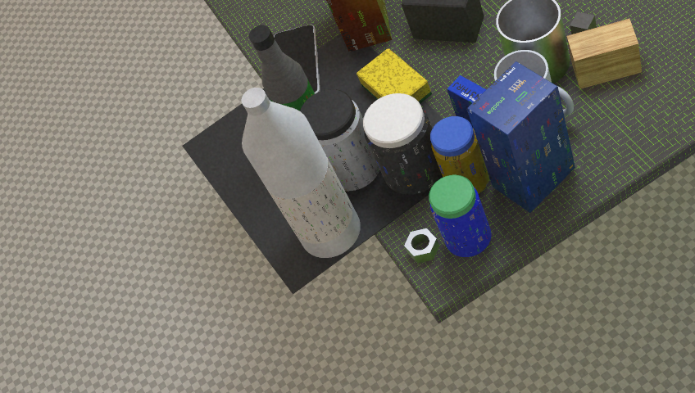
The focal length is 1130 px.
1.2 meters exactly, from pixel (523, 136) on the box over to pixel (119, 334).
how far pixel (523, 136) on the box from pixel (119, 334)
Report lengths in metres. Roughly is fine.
1.2 meters

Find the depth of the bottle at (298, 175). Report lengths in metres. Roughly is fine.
Around 1.3 meters

